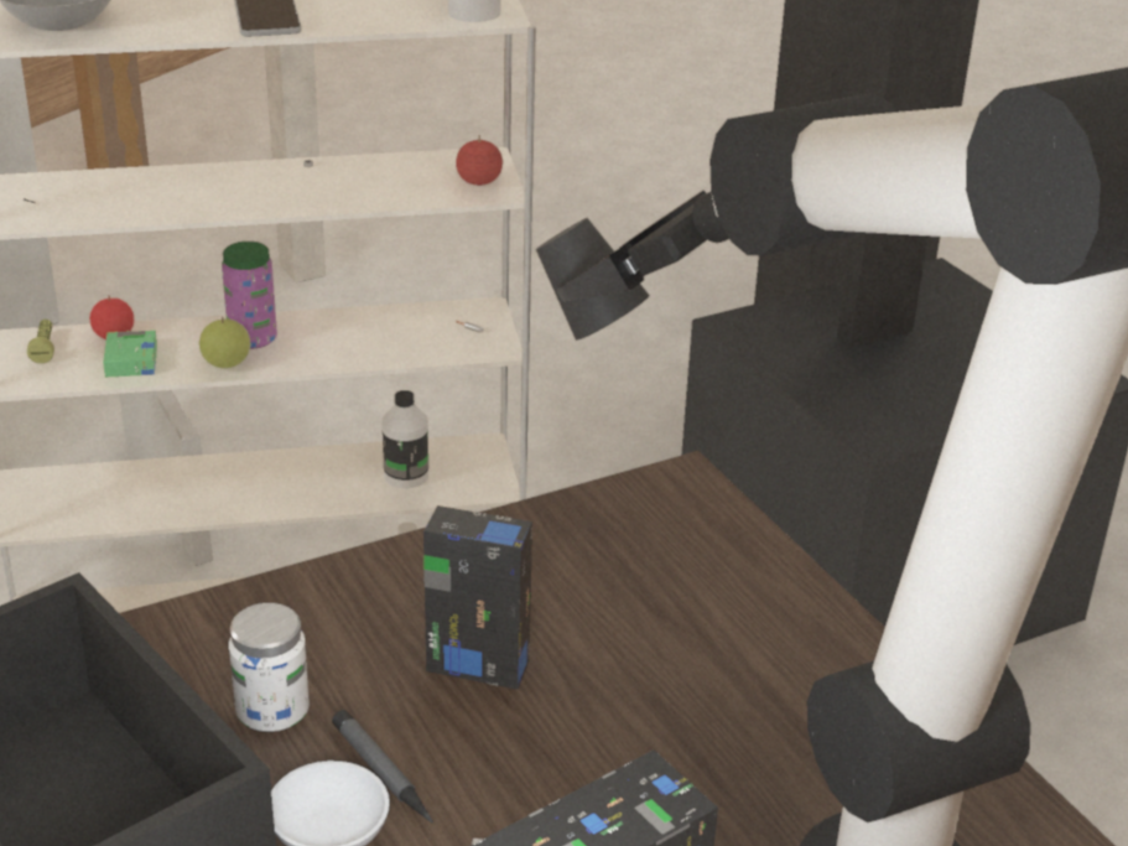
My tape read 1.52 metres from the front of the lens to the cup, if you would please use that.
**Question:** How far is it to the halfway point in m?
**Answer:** 0.76 metres

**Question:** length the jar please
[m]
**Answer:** approx. 0.11 metres

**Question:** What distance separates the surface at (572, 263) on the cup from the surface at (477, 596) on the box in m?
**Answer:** approx. 0.31 metres

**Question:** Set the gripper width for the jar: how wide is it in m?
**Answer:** approx. 0.06 metres

